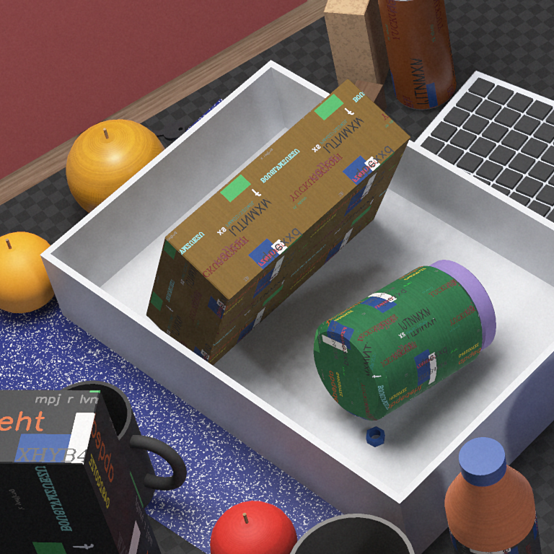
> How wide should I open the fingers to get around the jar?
In reality, the jar is 0.08 m wide.
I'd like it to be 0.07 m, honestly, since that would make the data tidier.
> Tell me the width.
The true width of the jar is 0.08 m.
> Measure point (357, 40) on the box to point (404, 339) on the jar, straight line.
Measured point to point, point (357, 40) on the box and point (404, 339) on the jar are 0.34 m apart.
